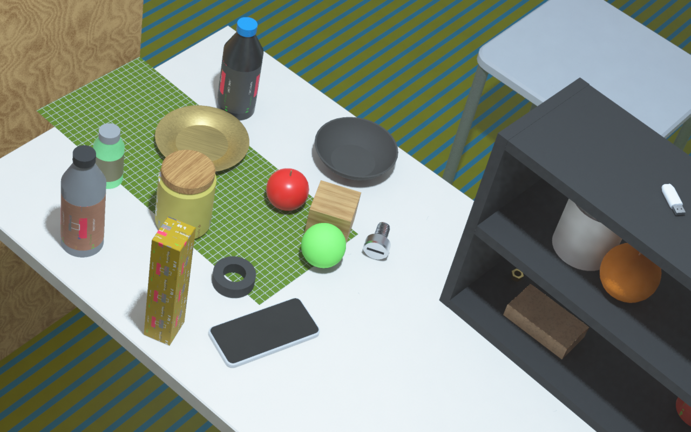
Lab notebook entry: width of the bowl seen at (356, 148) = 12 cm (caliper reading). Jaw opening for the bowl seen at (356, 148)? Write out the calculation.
Real size = 12.0 cm (from the question)
Answer: 12.0 cm
